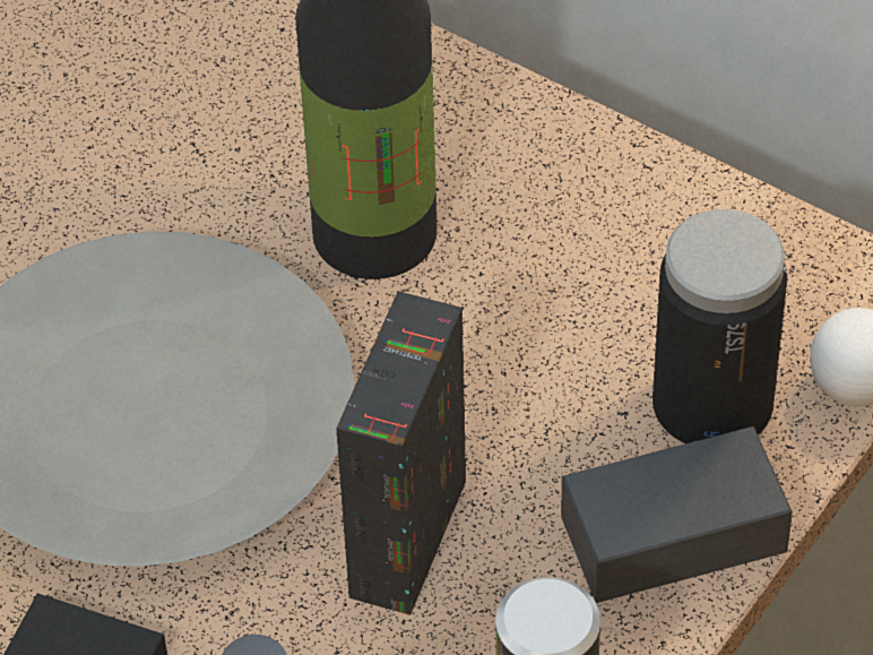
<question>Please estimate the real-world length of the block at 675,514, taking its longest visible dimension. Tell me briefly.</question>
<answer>It's about 0.12 metres long.</answer>
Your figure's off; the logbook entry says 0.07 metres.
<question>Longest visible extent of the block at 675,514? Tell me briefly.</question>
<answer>0.07 metres end to end.</answer>
